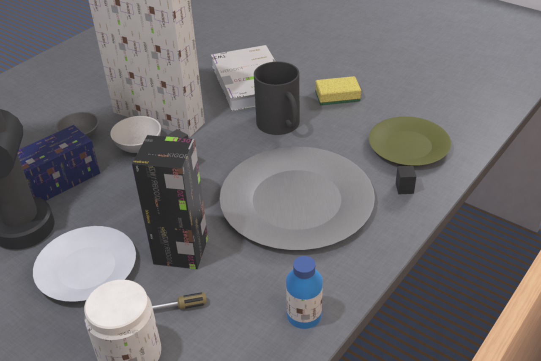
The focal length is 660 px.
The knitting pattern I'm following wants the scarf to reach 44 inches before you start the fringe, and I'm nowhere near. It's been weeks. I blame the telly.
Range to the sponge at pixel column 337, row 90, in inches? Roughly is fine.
Roughly 53 inches from the viewpoint.
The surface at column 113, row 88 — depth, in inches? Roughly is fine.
It's roughly 52 inches from the lens.
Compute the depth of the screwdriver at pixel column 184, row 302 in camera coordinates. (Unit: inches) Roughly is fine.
Maybe 38 inches.
